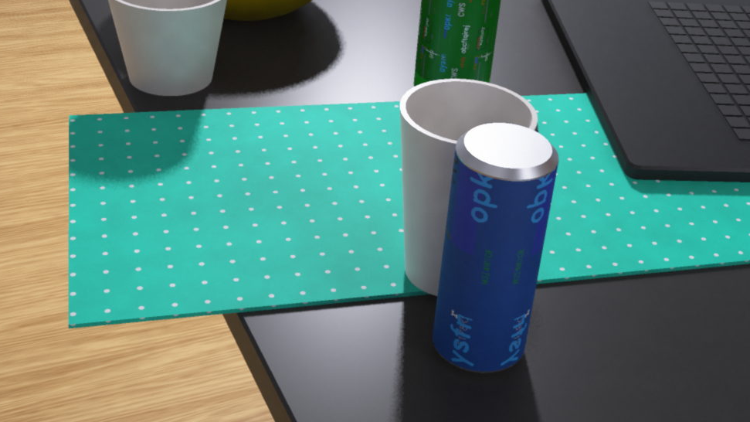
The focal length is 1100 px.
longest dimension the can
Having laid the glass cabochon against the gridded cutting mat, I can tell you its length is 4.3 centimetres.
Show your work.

Depth: about 58.8 cm
Edge pixels: (476, 371), (511, 124)
Size in pixels = sqrt((511 - 476)^2 + (371 - 124)^2) = 249 px
Physical size = depth * size in pixels / focal length = 58.8 * 249 / 1100 = 13.3 cm
